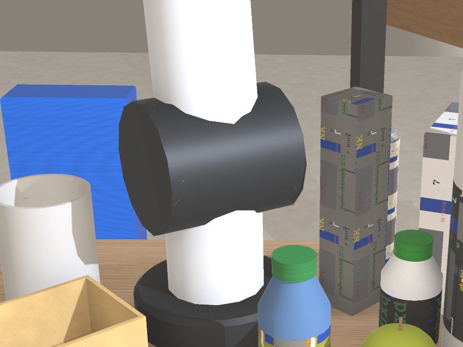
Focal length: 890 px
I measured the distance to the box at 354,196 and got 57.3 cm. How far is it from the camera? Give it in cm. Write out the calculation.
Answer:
Depth = 57.3 cm, as given
Answer: 57.3 cm
